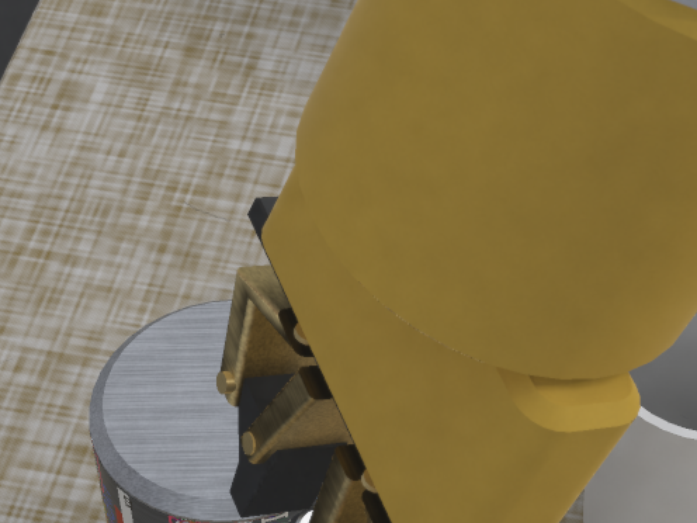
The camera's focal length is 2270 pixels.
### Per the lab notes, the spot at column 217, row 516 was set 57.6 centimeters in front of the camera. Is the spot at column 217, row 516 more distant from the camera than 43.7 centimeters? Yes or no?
Yes

